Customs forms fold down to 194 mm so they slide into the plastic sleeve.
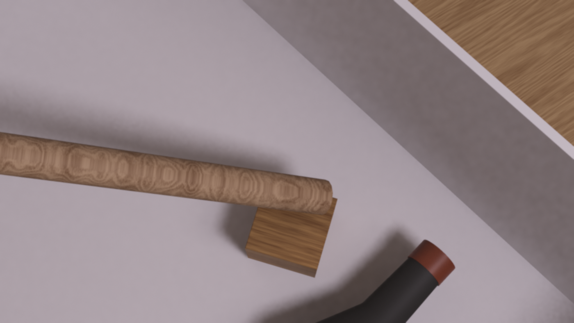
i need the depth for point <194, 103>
734 mm
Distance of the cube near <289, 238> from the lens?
656 mm
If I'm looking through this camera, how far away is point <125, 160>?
573 mm
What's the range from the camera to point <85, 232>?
710 mm
